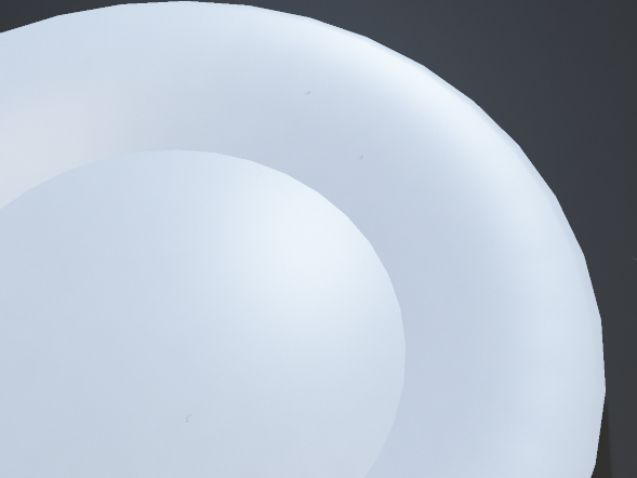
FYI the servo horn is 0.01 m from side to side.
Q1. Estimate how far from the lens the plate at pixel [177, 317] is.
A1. 0.321 m

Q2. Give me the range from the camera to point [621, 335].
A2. 0.324 m

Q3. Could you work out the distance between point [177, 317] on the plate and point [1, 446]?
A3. 0.057 m

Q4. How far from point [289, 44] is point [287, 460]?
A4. 0.134 m

